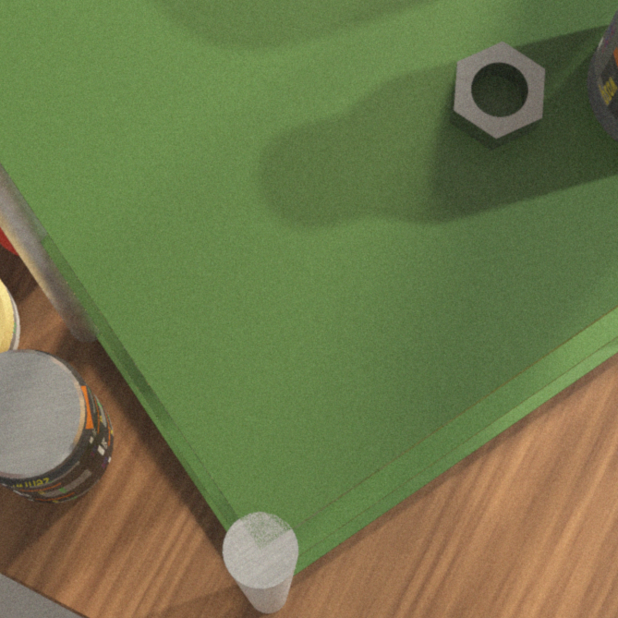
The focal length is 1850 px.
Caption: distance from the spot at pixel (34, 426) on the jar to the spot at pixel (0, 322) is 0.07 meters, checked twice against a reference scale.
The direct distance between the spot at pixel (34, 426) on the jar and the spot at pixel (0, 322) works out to 0.07 meters.
